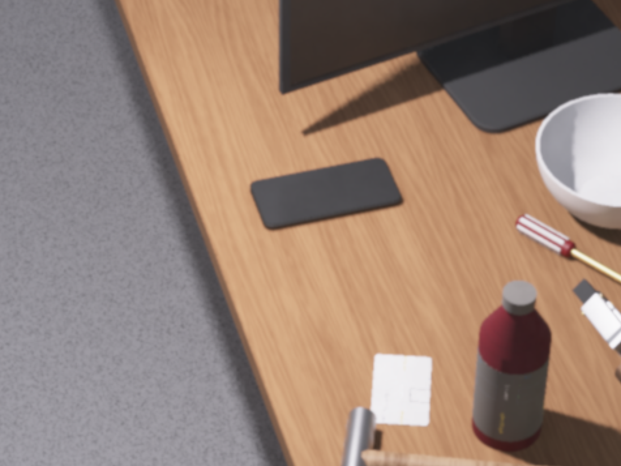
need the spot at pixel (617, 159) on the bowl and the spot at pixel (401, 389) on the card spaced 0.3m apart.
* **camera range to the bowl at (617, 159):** 2.43m
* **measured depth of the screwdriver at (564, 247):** 2.33m
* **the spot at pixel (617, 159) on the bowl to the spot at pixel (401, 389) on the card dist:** 0.39m
